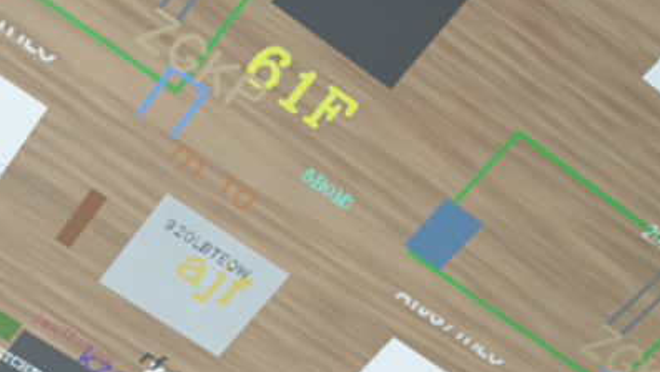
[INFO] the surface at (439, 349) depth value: 310 mm
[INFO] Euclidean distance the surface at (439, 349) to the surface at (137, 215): 125 mm
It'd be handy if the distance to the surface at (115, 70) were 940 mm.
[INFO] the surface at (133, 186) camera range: 269 mm
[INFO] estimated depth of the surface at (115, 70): 251 mm
